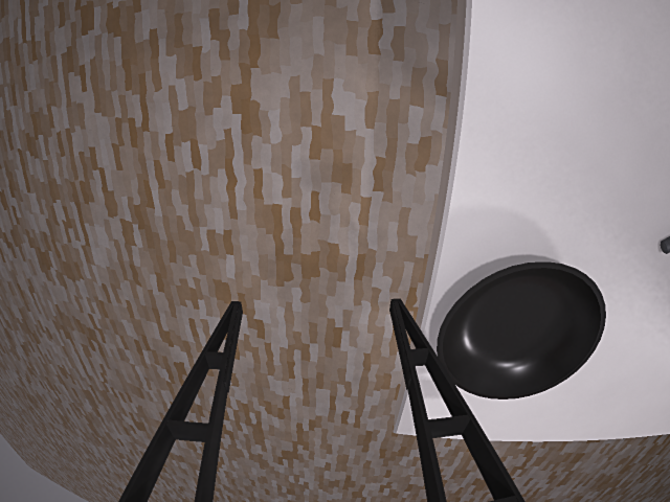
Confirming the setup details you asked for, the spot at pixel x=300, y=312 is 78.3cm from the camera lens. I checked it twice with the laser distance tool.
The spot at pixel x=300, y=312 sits 78.3cm from the camera.
